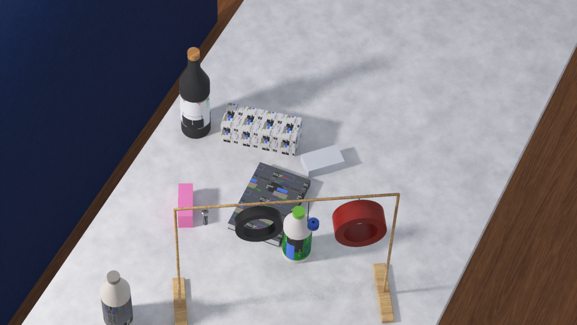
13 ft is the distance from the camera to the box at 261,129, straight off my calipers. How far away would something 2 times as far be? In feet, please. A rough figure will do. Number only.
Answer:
26
